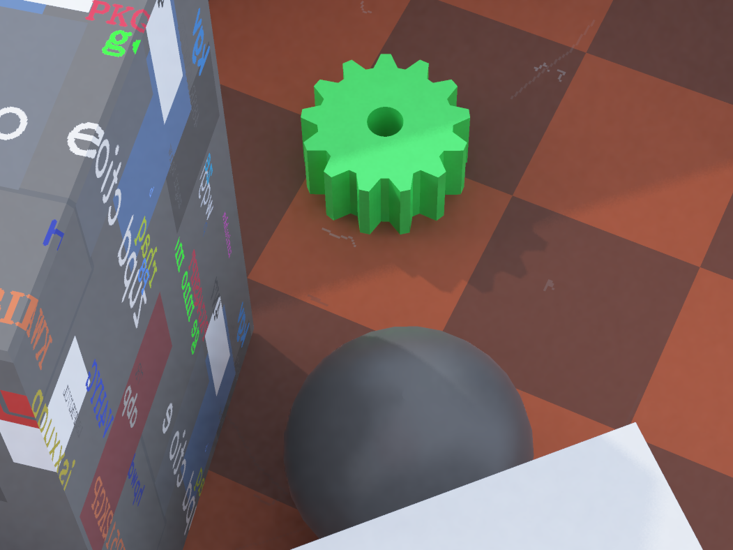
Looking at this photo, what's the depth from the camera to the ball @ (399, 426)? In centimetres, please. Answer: 26.1 cm
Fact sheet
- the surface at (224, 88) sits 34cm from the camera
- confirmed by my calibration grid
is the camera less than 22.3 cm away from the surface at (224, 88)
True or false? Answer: false
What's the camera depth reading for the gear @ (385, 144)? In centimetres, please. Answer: 31.5 cm
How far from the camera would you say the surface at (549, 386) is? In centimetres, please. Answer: 30.6 cm
